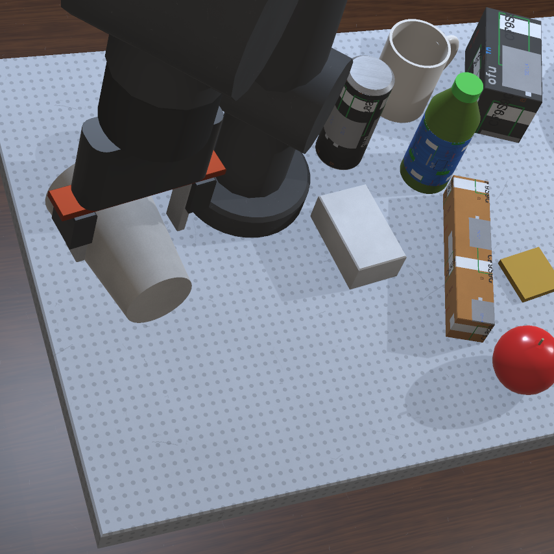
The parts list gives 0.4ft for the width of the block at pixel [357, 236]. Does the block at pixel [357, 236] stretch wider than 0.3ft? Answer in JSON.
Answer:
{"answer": true}
